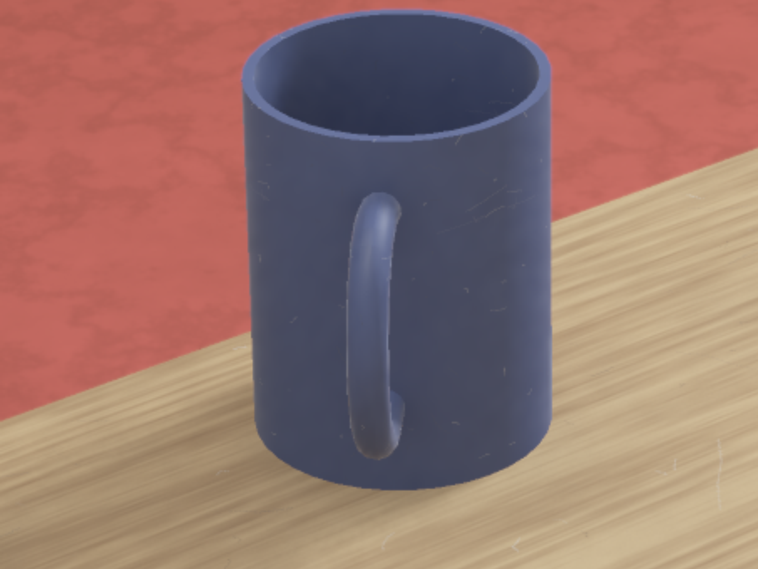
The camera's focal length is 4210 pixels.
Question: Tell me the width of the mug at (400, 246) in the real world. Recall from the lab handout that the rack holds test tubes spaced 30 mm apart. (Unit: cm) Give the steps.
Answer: Depth ≈ 104.4 cm
Edge pixels: (248, 249), (551, 249)
Size in the image = 551 - 248 = 303 px
Real size = depth * size in the image / focal length = 104.4 * 303 / 4210 = 7.5 cm
